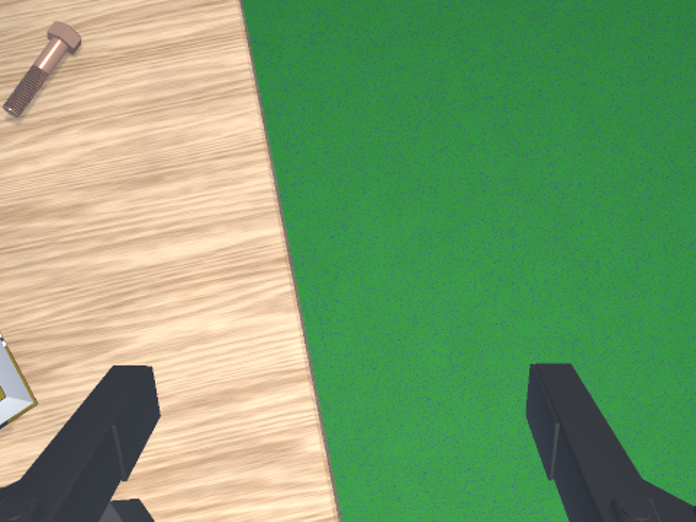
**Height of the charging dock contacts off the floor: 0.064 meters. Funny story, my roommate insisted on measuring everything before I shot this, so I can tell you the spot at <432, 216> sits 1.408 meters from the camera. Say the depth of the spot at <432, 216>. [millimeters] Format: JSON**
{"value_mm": 1408}

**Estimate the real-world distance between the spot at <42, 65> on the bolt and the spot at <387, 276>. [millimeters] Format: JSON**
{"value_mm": 948}

